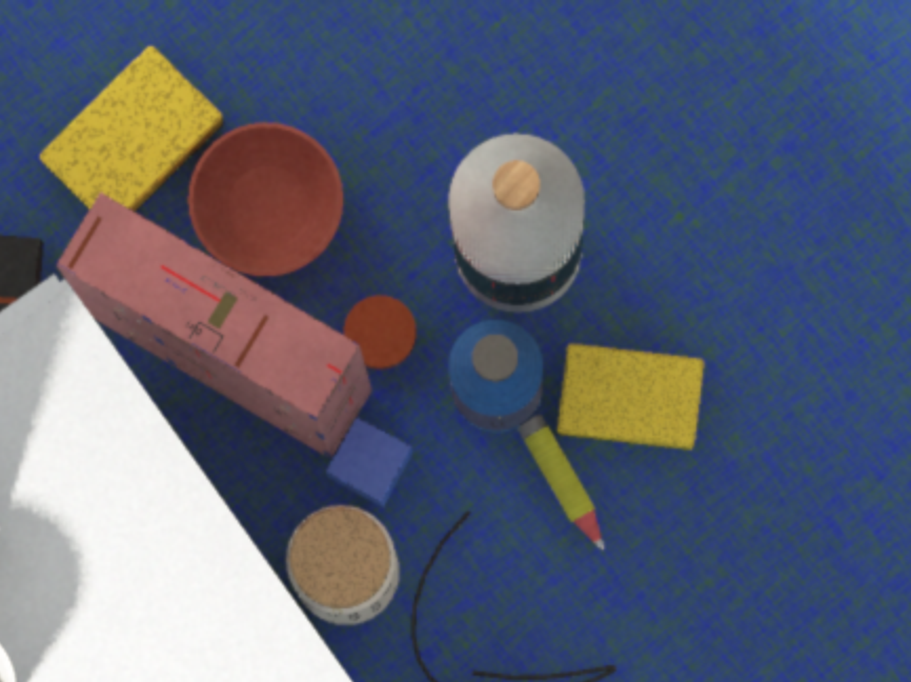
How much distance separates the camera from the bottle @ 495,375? Approx. 3.72 meters.
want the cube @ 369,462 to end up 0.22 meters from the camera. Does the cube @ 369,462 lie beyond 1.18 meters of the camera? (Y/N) Y.
